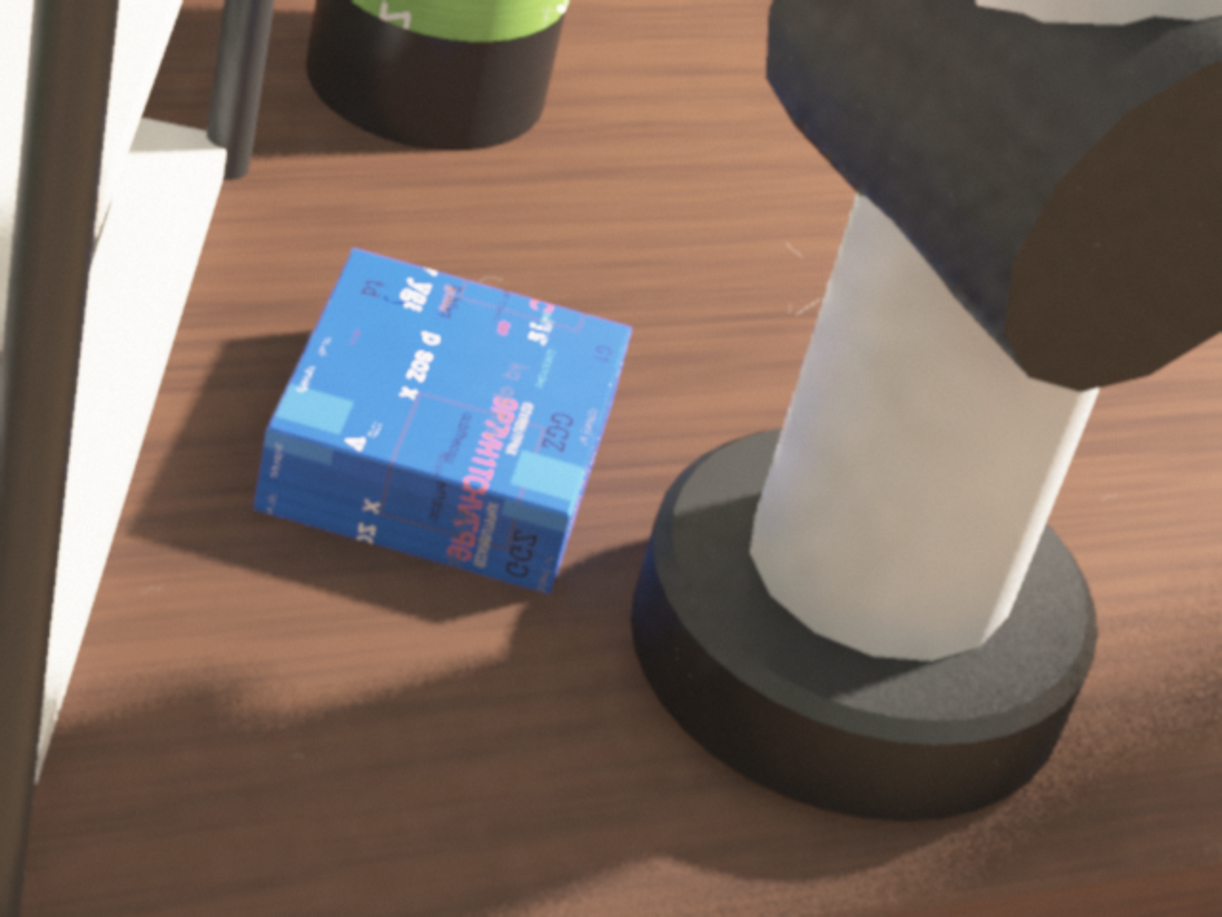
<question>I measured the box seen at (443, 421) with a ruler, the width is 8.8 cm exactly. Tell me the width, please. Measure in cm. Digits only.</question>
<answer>8.8</answer>
